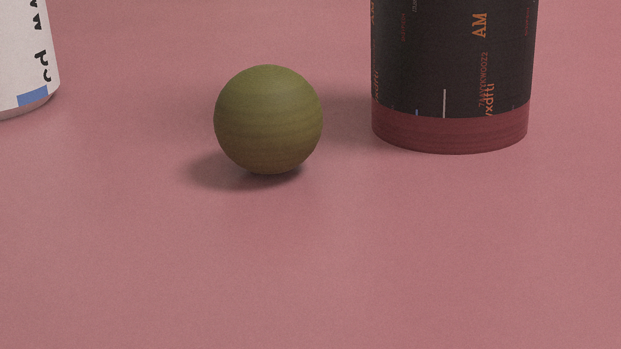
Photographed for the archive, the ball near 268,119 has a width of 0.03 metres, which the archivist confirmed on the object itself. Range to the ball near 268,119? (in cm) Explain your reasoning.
Physical size = 3.0 cm (your figure)
Edges: (229, 158), (306, 81)
Size in pixels = sqrt((306 - 229)**2 + (158 - 81)**2) = 109 px
Focal length ~ 750 px
Distance from the camera = focal length * physical size / size in pixels = 750 * 3.0 / 109 = 20.6 cm
